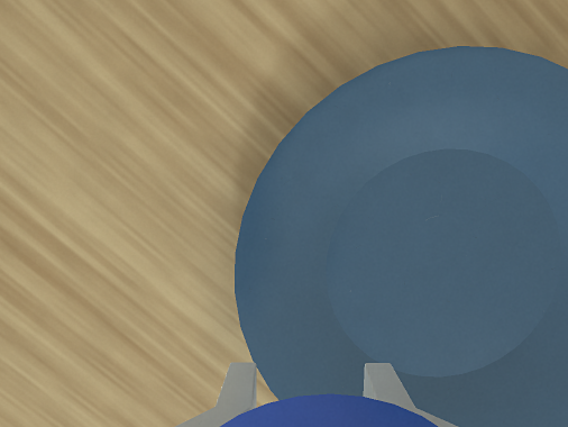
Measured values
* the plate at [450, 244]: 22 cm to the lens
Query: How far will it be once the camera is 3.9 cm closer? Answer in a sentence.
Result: That comes to 18.1 cm.
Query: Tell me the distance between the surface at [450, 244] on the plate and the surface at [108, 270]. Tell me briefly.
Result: 17.2 cm
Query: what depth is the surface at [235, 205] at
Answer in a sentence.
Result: The camera is 21.5 cm from the surface at [235, 205].
